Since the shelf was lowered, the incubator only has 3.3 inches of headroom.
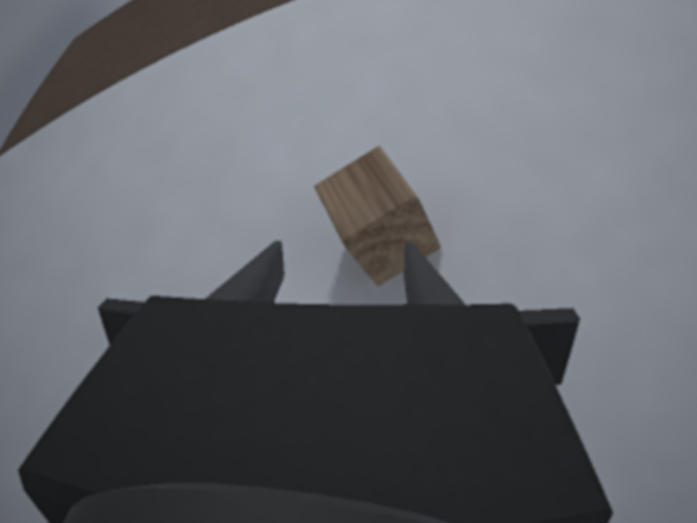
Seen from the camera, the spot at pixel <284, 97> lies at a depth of 13.2 inches.
